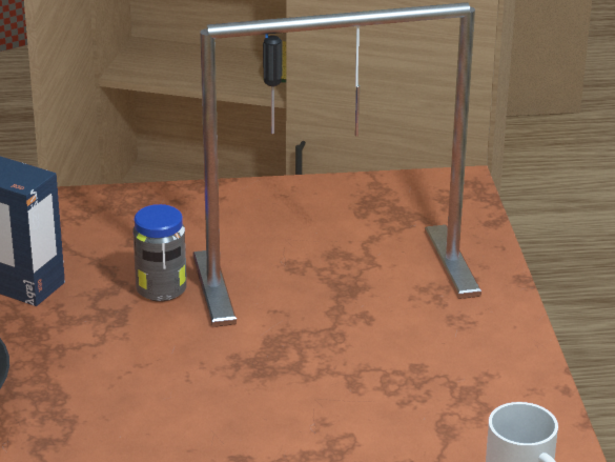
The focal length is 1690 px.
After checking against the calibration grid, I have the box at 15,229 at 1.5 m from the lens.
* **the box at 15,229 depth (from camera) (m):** 1.5
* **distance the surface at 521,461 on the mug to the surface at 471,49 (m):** 0.39
